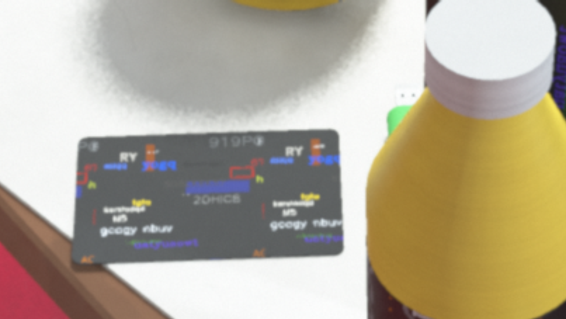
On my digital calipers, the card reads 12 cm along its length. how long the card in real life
It's 12 cm.
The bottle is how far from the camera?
That's 75.4 cm.
